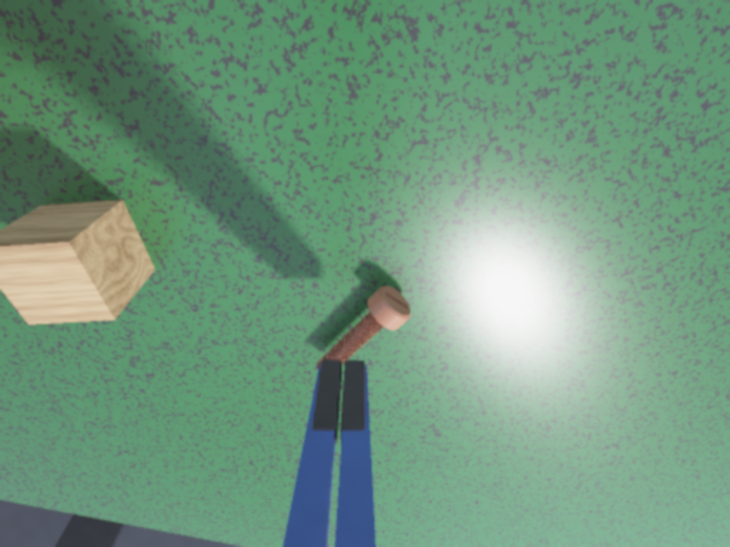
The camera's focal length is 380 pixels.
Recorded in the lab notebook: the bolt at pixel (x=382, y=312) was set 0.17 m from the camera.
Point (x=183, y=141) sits 0.14 m from the camera.
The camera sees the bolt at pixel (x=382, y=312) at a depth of 0.17 m.
